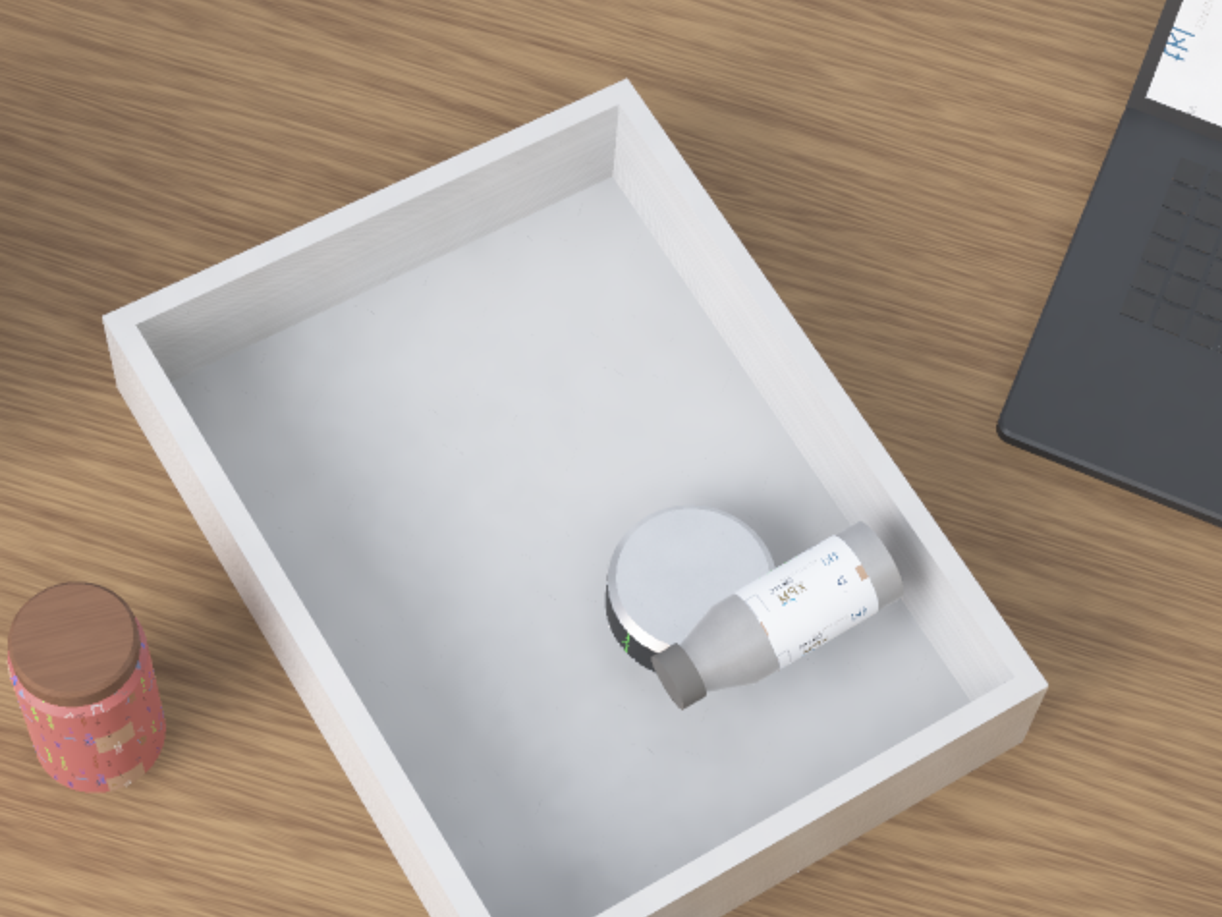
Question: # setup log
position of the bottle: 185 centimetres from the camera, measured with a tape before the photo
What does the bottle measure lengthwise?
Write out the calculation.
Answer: Depth = 185.0 cm, as given
Endpoints: (664, 684), (889, 553)
Span in the image = sqrt((889 - 664)**2 + (684 - 553)**2) = 260 px
Focal length ~ 2940 px
True span = depth * span in the image / focal length = 185.0 * 260 / 2940 = 16.4 cm
